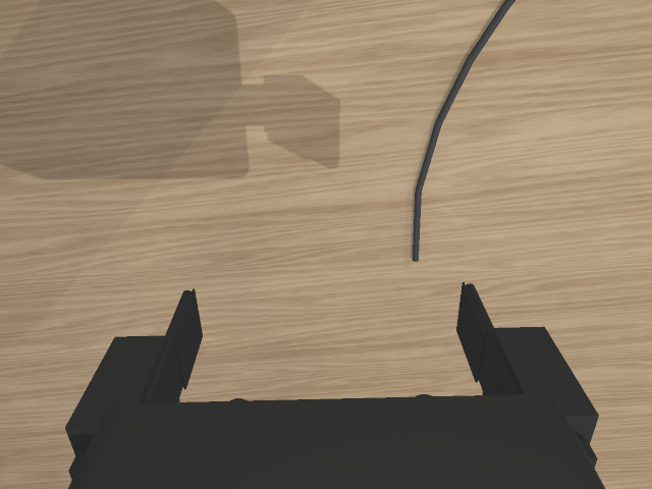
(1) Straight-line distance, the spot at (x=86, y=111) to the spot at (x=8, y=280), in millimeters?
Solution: 107 millimeters
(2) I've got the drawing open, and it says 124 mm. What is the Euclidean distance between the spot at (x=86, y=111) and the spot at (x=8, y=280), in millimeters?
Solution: 124 millimeters
